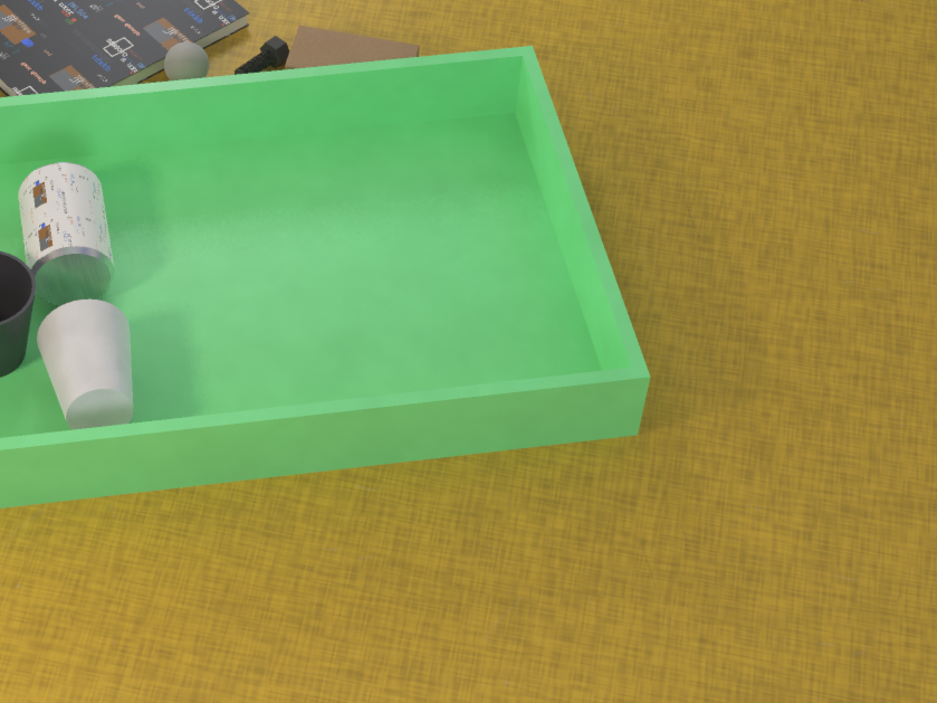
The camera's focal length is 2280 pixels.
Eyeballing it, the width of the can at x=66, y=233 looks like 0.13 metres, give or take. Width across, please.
0.07 metres

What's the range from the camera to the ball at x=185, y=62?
2.14 metres

